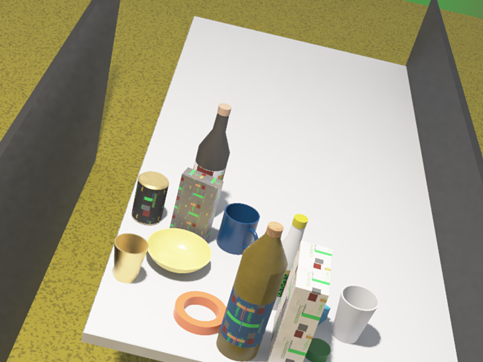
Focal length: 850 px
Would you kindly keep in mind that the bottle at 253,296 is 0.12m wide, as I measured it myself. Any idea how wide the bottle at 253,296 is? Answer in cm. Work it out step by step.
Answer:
Real span = 12.0 cm (from the question)
So the width is 12.0 cm.
